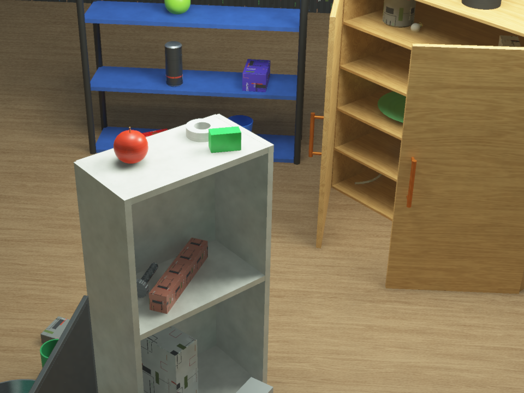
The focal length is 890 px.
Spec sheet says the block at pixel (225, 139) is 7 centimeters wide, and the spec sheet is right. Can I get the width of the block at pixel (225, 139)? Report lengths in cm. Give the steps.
Actual span ≈ 7.0 cm (as stated)
So the width is 7.0 cm.
